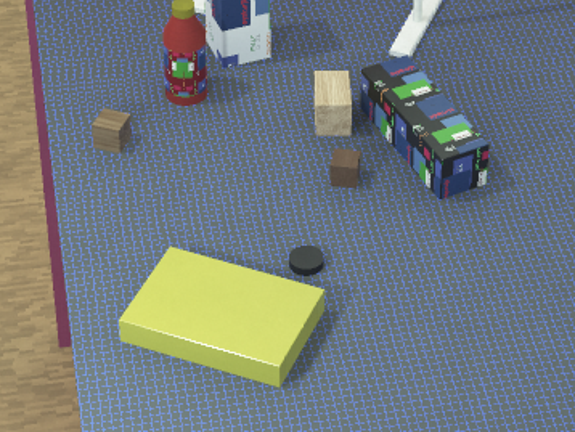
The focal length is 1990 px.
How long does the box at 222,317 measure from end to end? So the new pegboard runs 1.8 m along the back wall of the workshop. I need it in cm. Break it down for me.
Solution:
Distance ≈ 229.6 cm
Edge pixels: (138, 290), (307, 340)
Size in pixels = √((307 - 138)² + (340 - 290)²) = 176 px
Actual size = distance · size in pixels / focal length = 229.6 · 176 / 1990 = 20.3 cm
